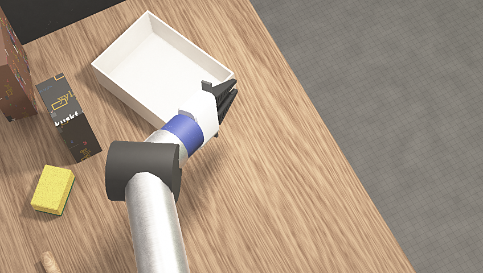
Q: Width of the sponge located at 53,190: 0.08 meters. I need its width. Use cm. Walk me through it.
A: True size = 8.0 cm (given)
There's nothing to calculate: the width is 8.0 cm.
